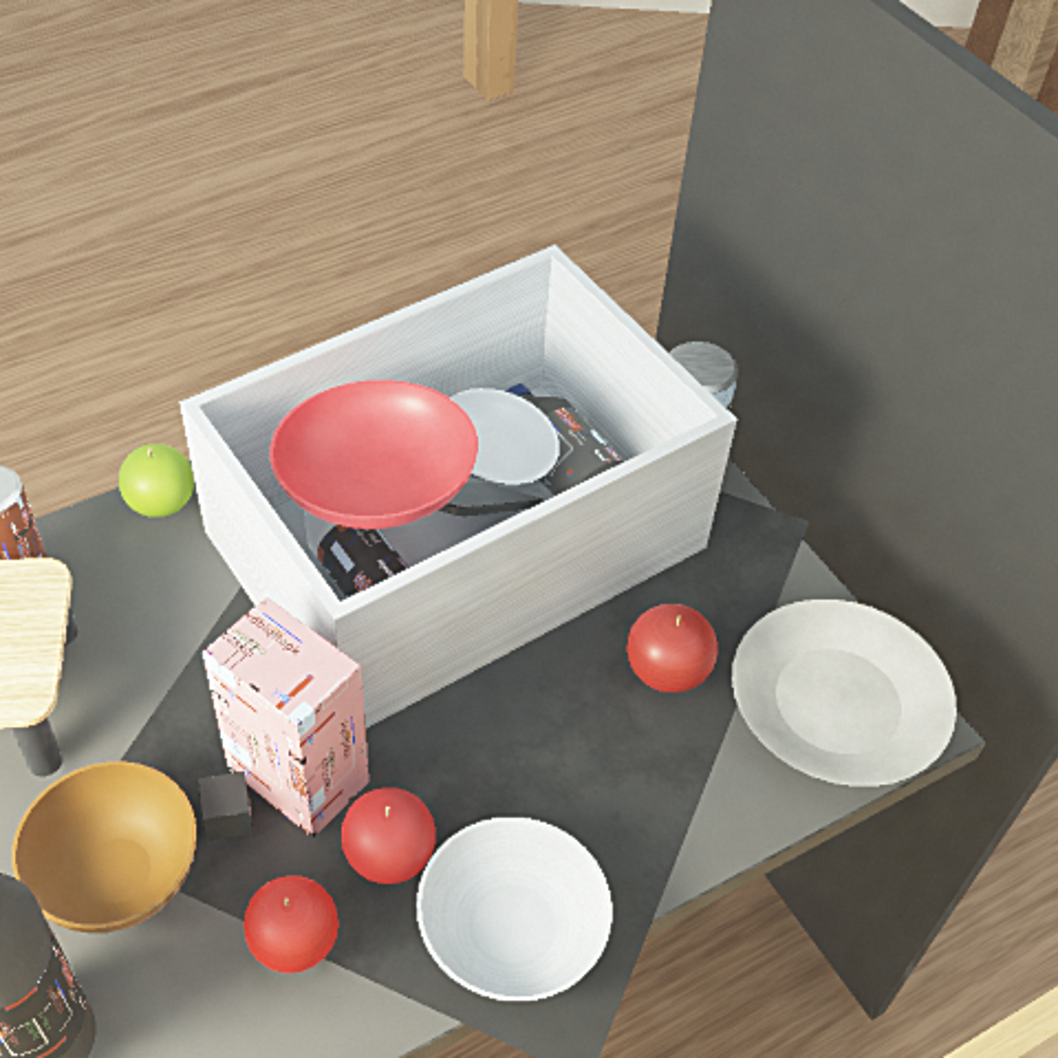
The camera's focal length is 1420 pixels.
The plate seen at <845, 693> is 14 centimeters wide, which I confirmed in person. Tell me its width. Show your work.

Actual span ≈ 14.0 cm (your figure)
Answer: 14.0 cm
